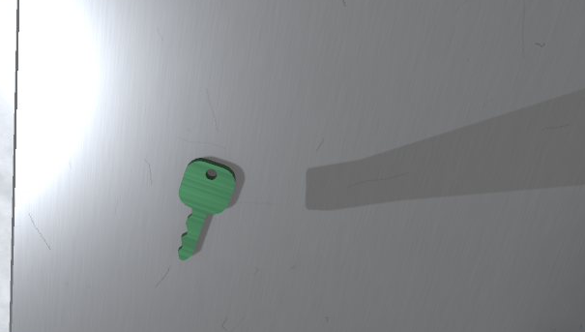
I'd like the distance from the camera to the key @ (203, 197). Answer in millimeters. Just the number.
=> 171
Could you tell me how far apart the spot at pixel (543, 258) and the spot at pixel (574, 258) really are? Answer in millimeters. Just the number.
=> 11
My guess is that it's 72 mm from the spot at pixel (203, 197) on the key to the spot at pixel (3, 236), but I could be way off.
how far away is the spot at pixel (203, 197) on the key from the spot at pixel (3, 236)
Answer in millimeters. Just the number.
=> 982
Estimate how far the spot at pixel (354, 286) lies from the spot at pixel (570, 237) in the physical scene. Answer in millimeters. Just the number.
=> 78
